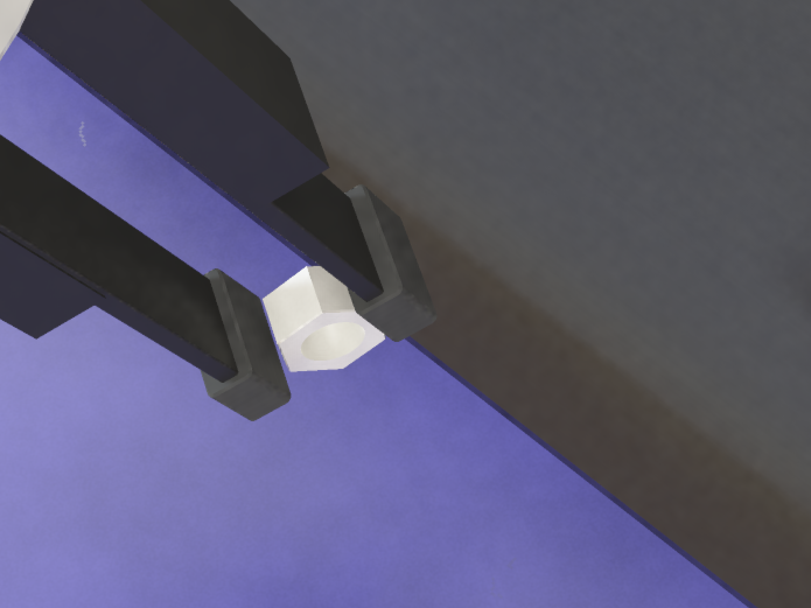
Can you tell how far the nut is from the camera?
33 cm.
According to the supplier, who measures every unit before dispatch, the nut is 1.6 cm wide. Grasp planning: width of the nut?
1.6 cm.
